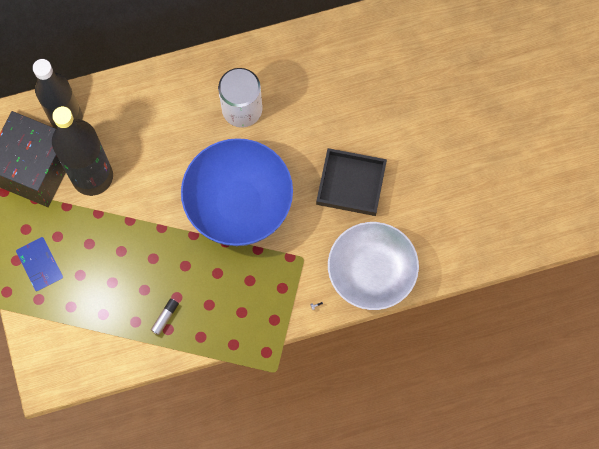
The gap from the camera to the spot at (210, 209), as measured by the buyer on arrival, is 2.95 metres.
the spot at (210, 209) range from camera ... 2.95 metres
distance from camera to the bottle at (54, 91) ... 2.82 metres
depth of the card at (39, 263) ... 2.92 metres
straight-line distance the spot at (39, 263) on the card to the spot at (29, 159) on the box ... 0.24 metres
